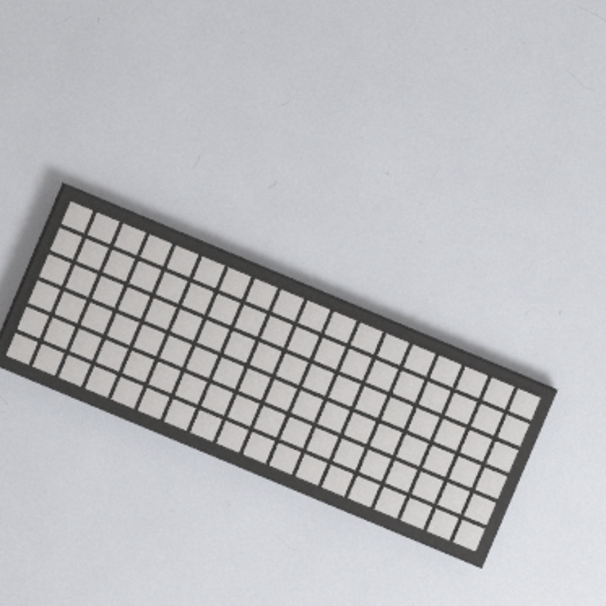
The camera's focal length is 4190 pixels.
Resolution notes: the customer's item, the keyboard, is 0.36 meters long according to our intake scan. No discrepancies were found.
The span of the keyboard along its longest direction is 0.36 meters.
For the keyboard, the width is 0.13 meters.
